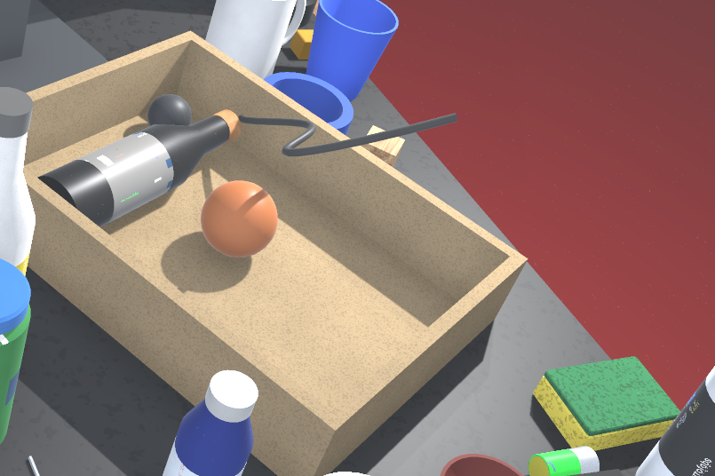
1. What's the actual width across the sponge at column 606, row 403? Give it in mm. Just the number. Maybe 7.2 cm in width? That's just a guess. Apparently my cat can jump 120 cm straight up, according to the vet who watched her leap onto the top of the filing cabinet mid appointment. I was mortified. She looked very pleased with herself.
75
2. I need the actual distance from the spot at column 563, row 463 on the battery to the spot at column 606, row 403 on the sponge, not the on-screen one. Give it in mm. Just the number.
86
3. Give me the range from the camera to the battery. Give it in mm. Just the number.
882
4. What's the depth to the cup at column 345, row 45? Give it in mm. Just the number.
1200
